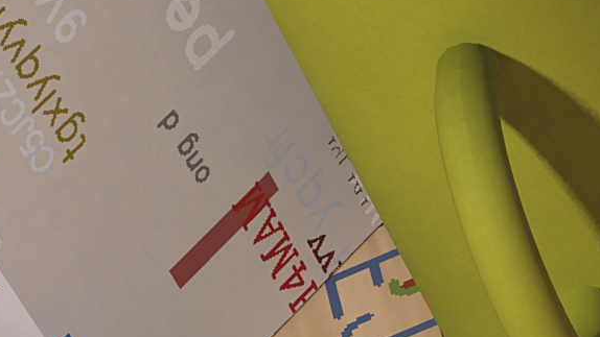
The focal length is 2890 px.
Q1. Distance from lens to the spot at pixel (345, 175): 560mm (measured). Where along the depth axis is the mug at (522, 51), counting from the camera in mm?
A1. That's 459mm.

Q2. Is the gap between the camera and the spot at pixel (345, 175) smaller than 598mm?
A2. Yes.

